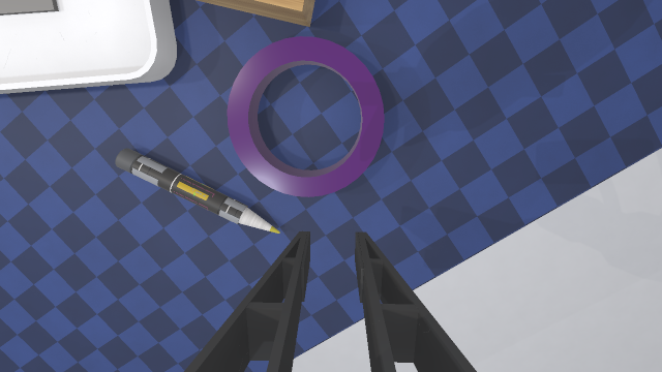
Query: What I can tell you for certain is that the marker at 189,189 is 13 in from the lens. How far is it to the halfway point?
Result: 6.5 in
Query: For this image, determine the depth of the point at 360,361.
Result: 61.5 in
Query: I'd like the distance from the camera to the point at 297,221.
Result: 14 in
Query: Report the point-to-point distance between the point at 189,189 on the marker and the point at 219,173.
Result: 1.3 in
